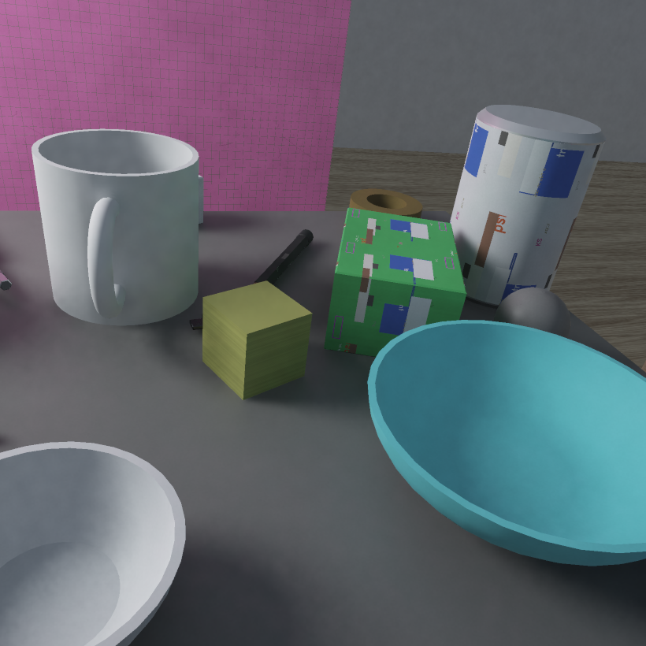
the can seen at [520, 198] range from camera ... 33 centimeters
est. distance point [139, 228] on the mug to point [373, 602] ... 20 centimeters
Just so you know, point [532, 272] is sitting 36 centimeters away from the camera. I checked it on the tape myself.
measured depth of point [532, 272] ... 36 centimeters
